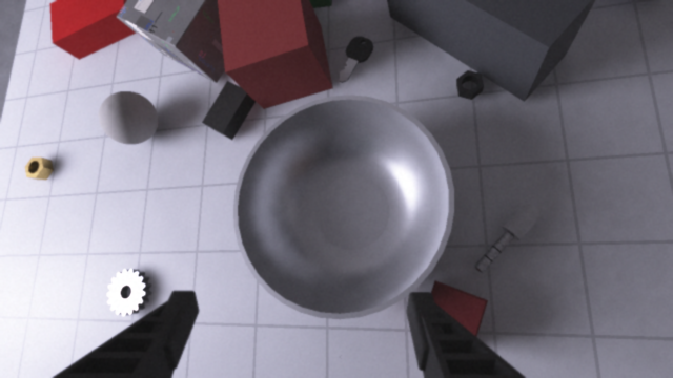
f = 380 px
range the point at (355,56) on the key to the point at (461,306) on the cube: 19 cm
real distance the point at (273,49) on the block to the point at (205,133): 11 cm
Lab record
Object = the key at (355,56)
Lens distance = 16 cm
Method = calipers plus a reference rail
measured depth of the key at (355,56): 16 cm
